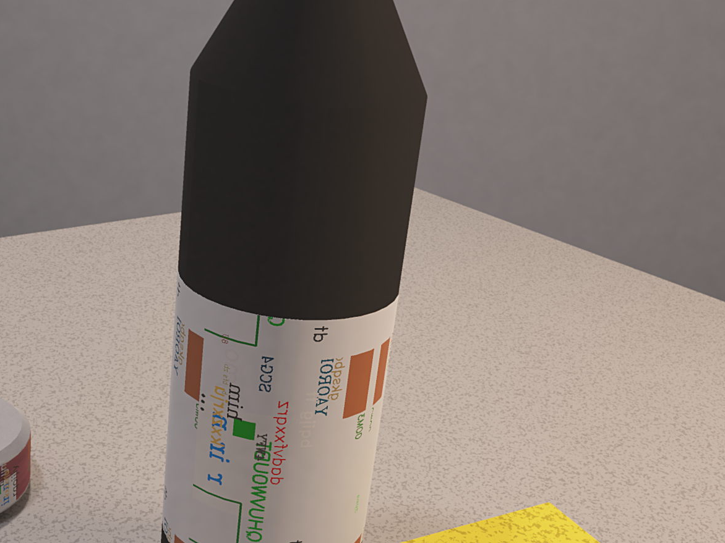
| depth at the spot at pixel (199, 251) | 35 centimeters |
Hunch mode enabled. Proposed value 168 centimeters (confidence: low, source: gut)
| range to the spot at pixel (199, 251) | 35 centimeters |
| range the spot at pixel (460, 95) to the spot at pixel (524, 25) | 27 centimeters |
